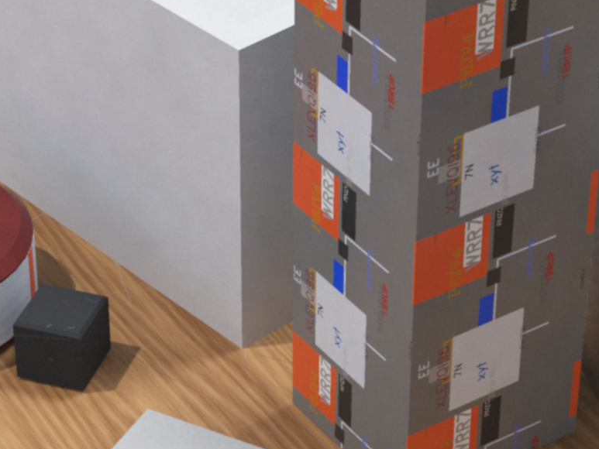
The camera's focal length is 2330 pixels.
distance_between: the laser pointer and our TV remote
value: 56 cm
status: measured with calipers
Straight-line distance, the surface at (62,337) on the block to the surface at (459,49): 20 cm.
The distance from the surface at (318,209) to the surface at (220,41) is 7 cm.
